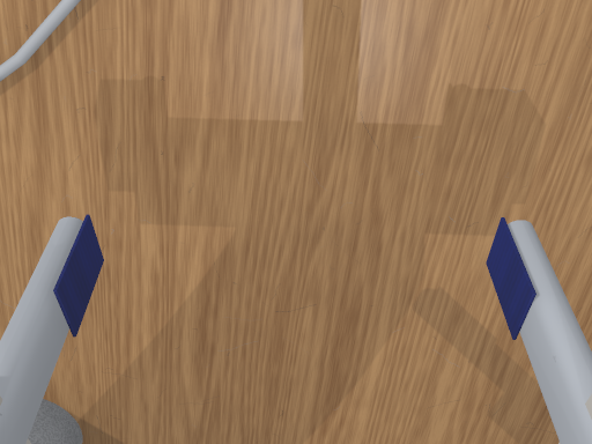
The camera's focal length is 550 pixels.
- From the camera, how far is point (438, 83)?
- 0.203 m
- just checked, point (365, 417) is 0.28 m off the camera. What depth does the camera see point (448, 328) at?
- 0.252 m
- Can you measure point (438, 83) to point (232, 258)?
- 0.111 m
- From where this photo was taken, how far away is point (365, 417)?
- 0.28 m
